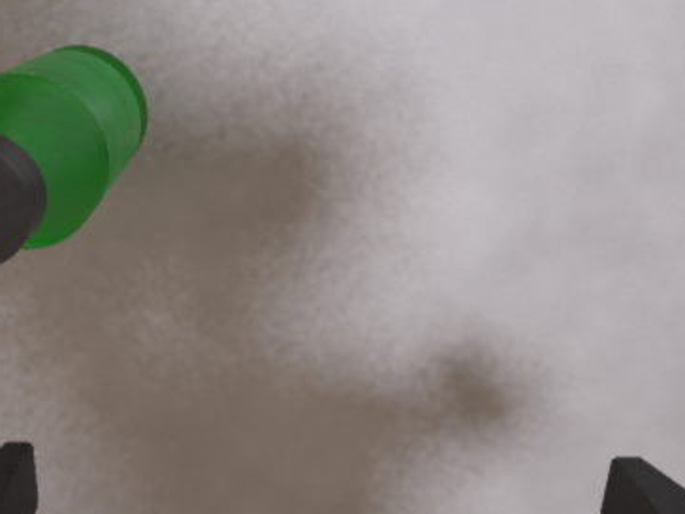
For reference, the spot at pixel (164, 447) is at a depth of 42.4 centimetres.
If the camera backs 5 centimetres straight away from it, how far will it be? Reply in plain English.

Going by the figure you gave, it's 47.4 centimetres.

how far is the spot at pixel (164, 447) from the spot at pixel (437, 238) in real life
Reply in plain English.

Measured in 3D, the distance from the spot at pixel (437, 238) to the spot at pixel (164, 447) is 19.1 centimetres.

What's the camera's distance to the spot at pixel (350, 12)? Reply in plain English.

The distance between the lens and the spot at pixel (350, 12) is 34.6 centimetres.

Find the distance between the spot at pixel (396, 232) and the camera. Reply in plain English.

The camera is separated from the spot at pixel (396, 232) by 38.7 centimetres.

